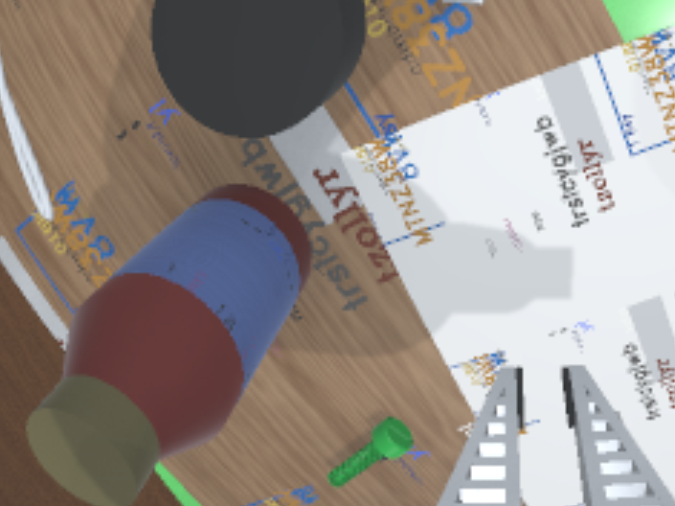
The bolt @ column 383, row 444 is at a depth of 24.3 cm.
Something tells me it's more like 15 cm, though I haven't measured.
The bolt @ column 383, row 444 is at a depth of 24.3 cm.
